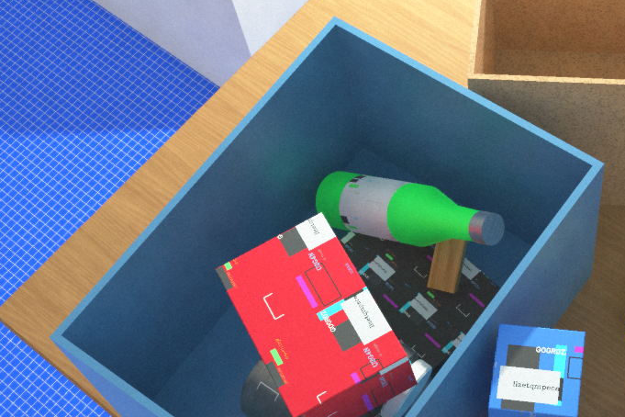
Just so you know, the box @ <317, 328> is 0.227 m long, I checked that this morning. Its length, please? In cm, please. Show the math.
Actual span = 22.7 cm (your figure)
There's nothing to calculate: the length is 22.7 cm.
